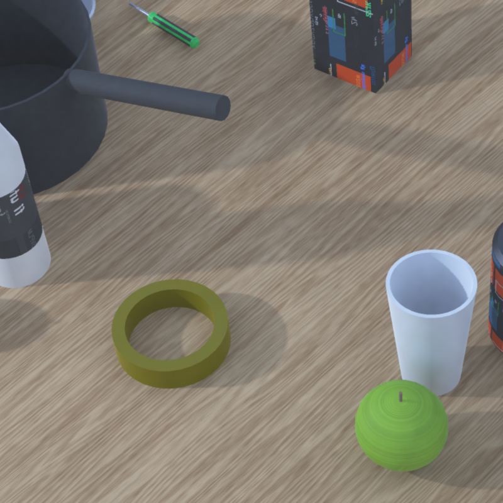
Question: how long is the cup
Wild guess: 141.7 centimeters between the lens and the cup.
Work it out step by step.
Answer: Depth ≈ 112.8 cm
Opposite edges: (413, 381), (437, 250)
Apparent span = √((437 - 413)² + (381 - 250)²) = 133 px
Focal length ≈ 1460 px
Real span = depth · apparent span / focal length = 112.8 · 133 / 1460 = 10.3 cm
